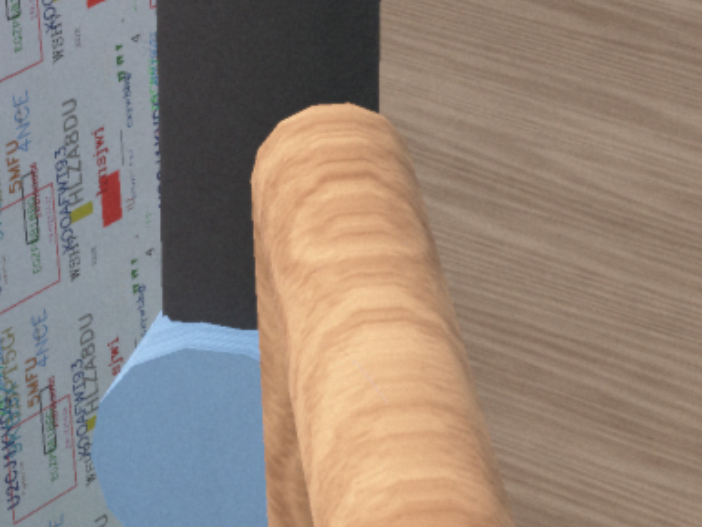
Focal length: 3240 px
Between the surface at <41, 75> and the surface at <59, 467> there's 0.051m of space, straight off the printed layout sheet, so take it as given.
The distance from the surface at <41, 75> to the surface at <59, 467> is 0.051m.
